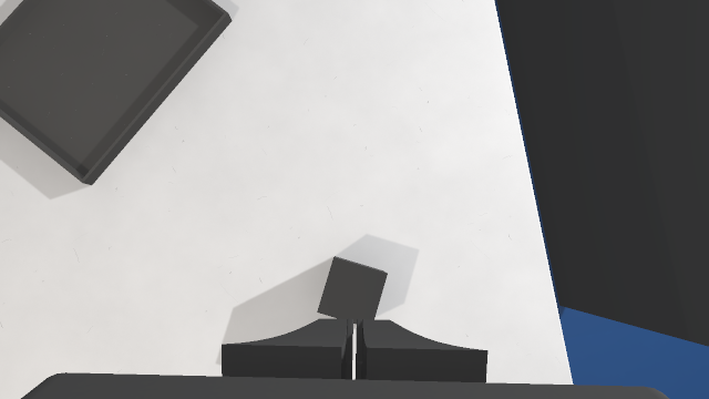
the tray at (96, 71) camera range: 17.2 inches.
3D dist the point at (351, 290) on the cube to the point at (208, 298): 5.2 inches.
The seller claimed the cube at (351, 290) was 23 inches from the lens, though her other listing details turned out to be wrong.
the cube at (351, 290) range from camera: 15.1 inches.
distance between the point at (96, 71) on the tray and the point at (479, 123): 13.7 inches.
